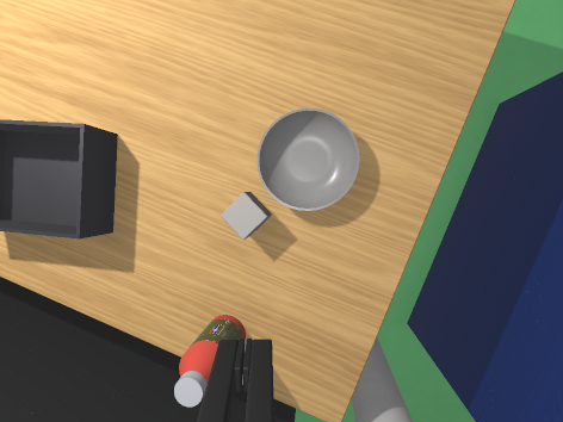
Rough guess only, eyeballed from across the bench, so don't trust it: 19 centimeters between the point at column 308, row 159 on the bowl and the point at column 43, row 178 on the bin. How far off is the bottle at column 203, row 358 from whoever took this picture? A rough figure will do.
Seen from the camera, the bottle at column 203, row 358 lies at a depth of 35 centimeters.
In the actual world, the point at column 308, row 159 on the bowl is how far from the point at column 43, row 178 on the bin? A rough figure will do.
The 3D distance between the point at column 308, row 159 on the bowl and the point at column 43, row 178 on the bin comes to 39 centimeters.
